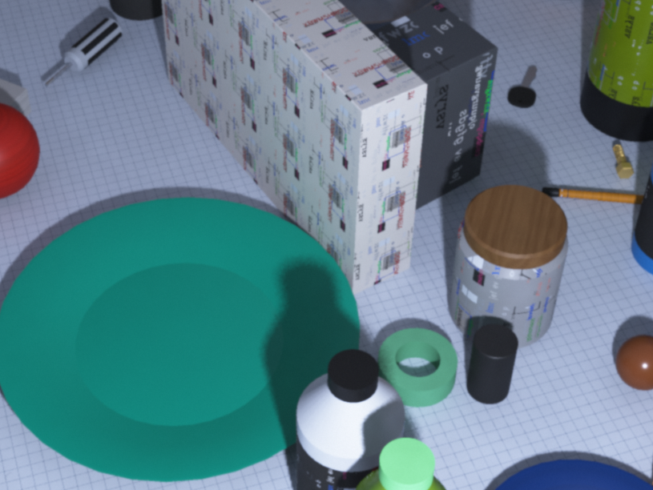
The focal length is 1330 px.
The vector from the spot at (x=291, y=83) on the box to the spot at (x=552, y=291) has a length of 0.237 m.
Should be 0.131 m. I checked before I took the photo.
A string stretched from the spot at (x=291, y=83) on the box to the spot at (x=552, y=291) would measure 0.131 m.
